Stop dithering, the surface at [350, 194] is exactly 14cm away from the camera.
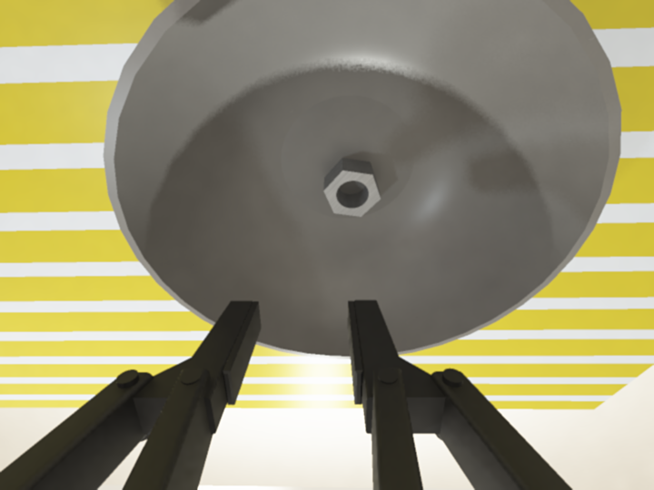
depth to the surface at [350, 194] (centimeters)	14
